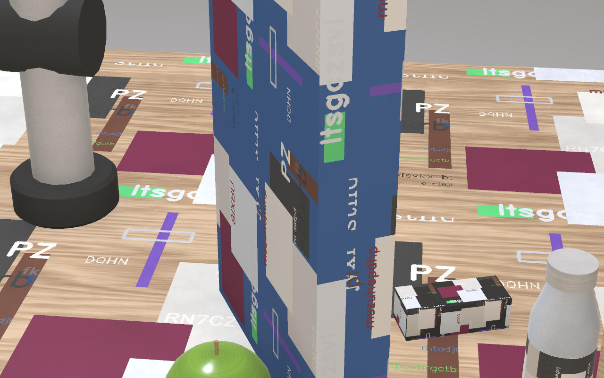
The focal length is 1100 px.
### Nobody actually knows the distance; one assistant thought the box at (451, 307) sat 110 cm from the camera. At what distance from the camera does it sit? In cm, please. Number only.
80.3

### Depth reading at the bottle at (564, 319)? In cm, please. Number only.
64.8

